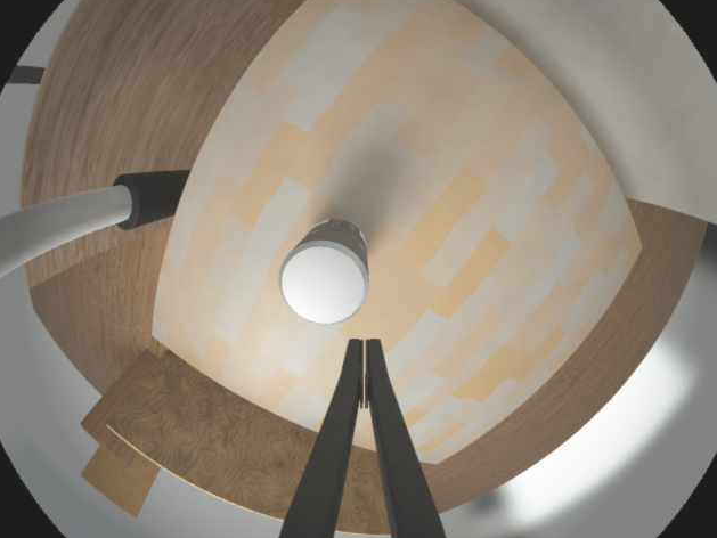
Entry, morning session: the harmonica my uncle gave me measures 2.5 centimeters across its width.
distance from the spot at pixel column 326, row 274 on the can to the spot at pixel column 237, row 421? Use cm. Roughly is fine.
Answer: 54 centimeters
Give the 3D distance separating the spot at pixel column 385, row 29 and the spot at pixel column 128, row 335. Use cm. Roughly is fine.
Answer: 267 centimeters
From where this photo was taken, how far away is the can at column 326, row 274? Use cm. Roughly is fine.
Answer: 19 centimeters
